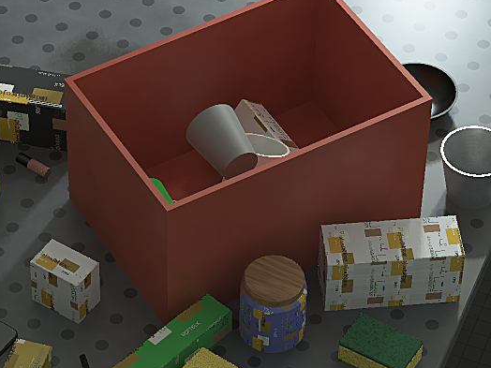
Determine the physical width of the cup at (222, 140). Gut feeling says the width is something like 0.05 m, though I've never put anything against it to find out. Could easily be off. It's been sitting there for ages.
0.06 m

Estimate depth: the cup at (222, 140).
3.17 m

